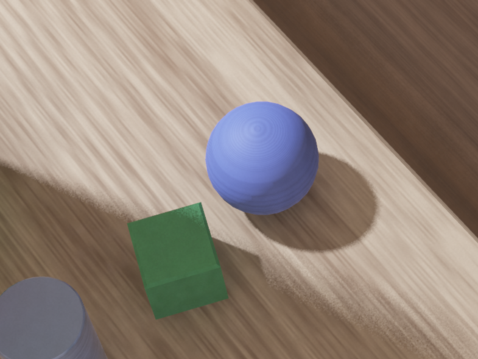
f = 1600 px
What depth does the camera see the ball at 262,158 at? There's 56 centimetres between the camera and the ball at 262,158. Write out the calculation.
Distance from the camera = 56.0 cm, as given
So the depth is 56.0 cm.
